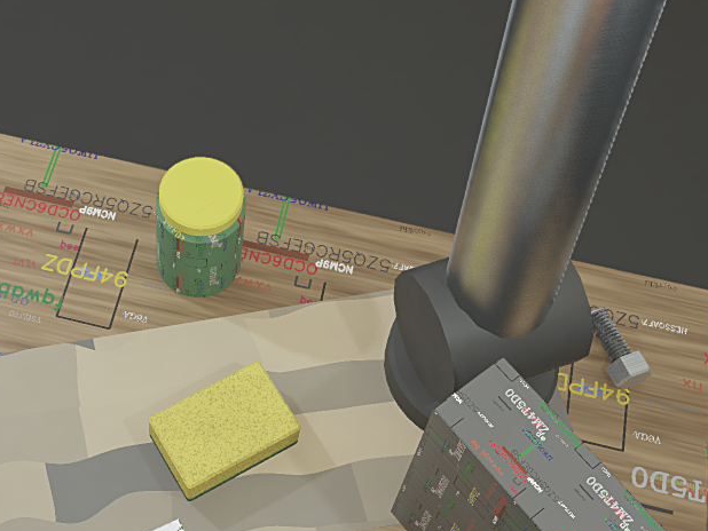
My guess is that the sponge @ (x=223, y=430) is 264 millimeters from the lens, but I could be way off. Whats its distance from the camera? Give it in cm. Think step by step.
Real span ≈ 7.4 cm
Edges: (202, 389), (247, 470)
Apparent span = √((247 - 202)² + (470 - 389)²) = 93 px
Focal length ≈ 1360 px
Depth = focal length · real span / apparent span = 1360 · 7.4 / 93 = 108.2 cm
